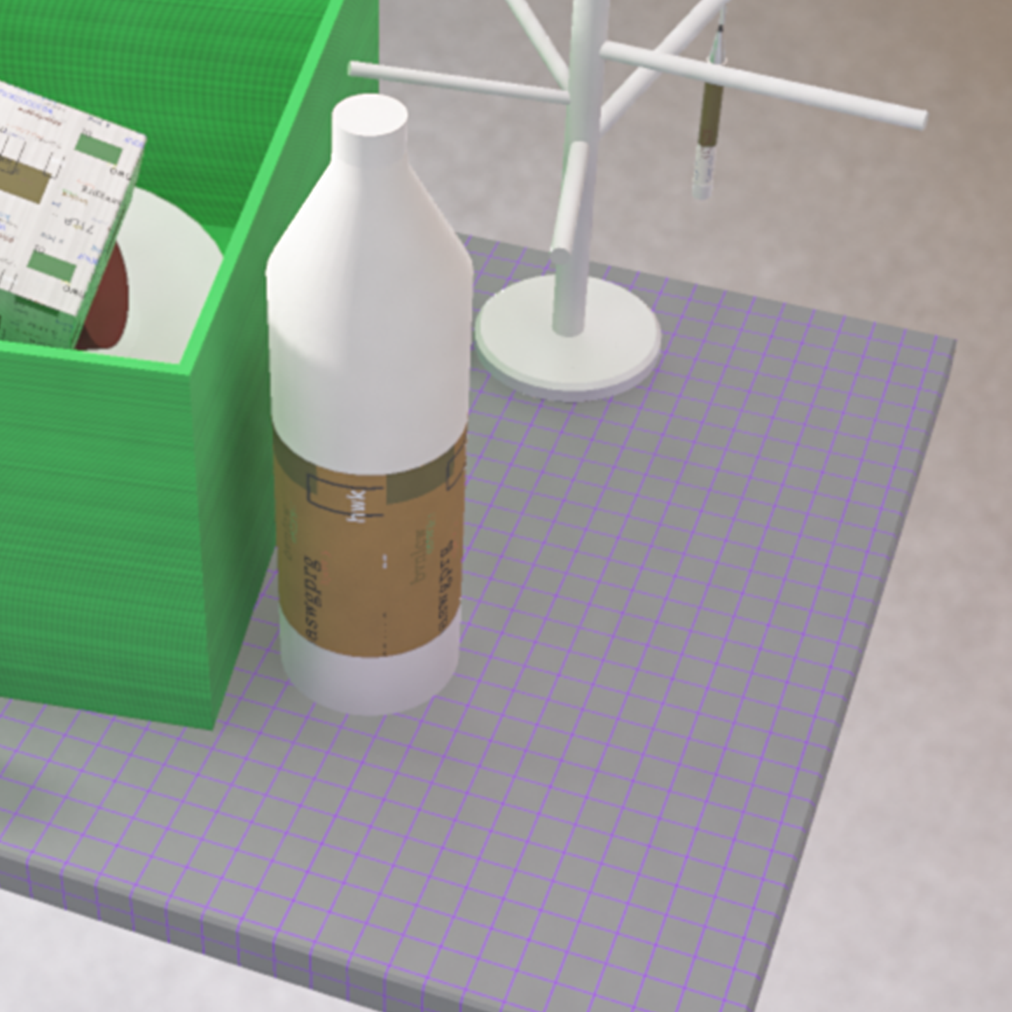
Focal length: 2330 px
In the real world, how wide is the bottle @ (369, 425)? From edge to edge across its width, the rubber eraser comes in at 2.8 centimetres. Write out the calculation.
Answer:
Distance ≈ 101.3 cm
Edge pixels: (271, 405), (467, 405)
Apparent size = 467 − 271 = 196 px
True size = distance × apparent size / focal length = 101.3 × 196 / 2330 = 8.5 cm
